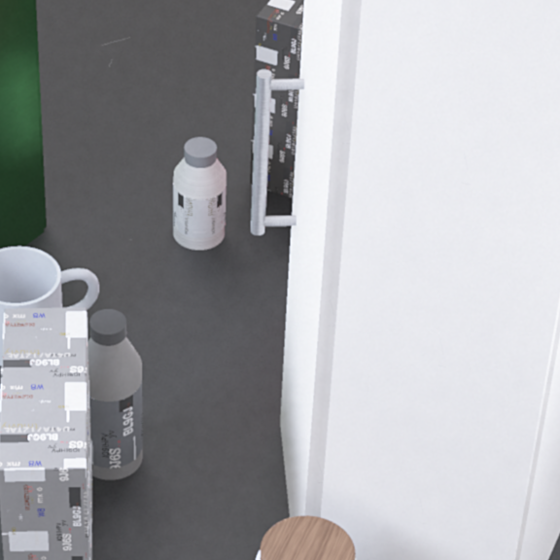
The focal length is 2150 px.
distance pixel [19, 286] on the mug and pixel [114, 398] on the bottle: 0.8 feet
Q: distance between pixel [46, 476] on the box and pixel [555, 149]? 1.5 feet
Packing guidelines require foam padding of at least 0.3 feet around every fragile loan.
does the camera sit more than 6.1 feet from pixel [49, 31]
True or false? true
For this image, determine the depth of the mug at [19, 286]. 6.4 feet
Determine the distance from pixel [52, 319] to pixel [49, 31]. 2.3 feet
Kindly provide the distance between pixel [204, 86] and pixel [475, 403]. 2.7 feet
